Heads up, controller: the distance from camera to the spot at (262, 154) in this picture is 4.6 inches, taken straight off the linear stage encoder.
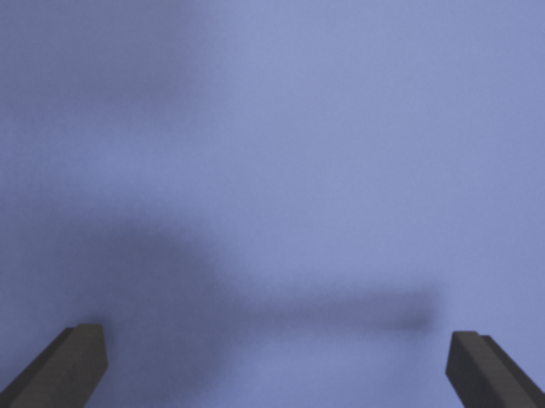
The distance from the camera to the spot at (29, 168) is 4.4 inches.
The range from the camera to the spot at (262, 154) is 4.6 inches.
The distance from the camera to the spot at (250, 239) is 4.8 inches.
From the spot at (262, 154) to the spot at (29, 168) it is 2.7 inches.
